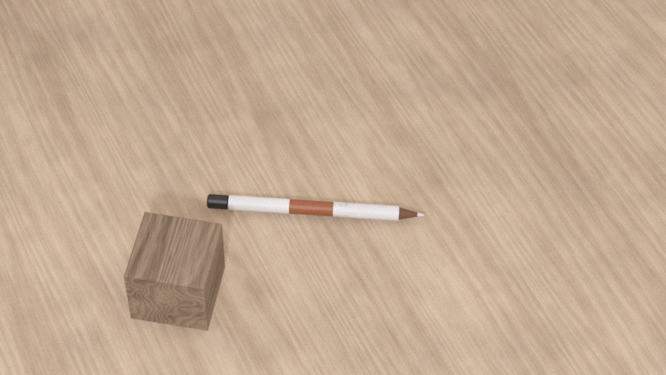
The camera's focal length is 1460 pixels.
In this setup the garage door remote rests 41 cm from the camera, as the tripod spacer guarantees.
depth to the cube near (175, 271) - 89 cm
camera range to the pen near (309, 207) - 97 cm
